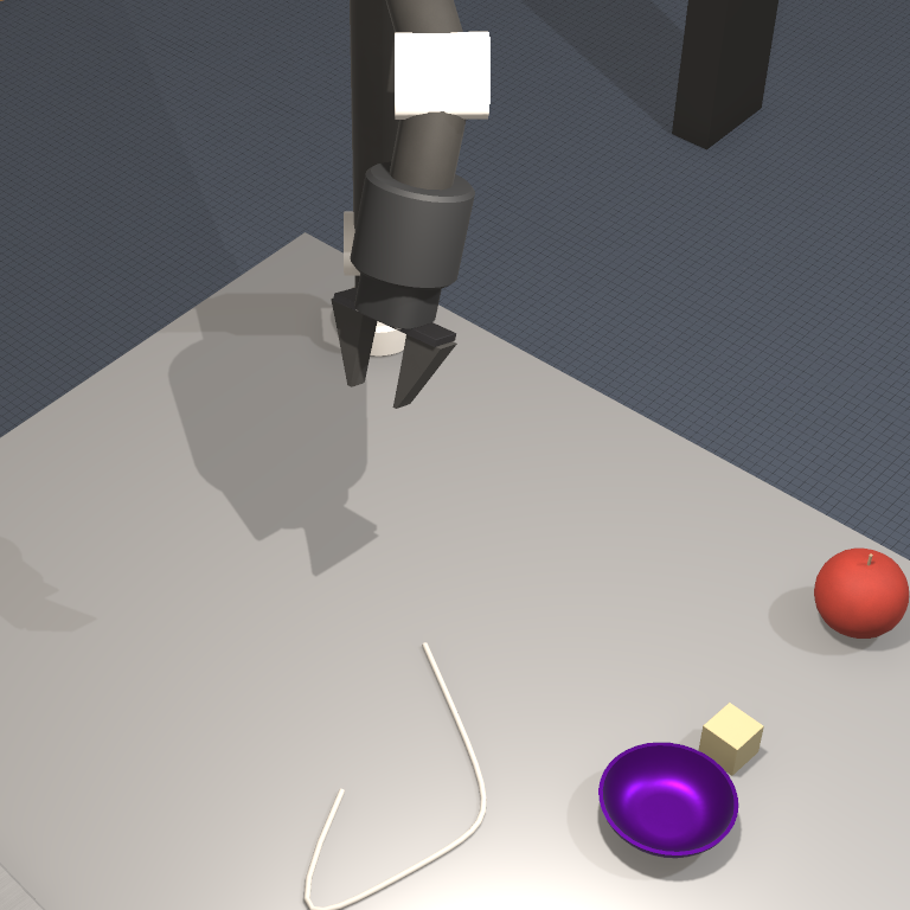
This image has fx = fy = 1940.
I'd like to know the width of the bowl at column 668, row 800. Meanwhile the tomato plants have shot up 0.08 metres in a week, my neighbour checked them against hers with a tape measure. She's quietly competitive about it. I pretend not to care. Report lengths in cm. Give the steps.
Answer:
Distance from the camera ≈ 135.4 cm
Edge pixels: (598, 799), (737, 799)
Size in the image = 737 − 598 = 139 px
Real size = distance from the camera × size in the image / focal length = 135.4 × 139 / 1940 = 9.7 cm
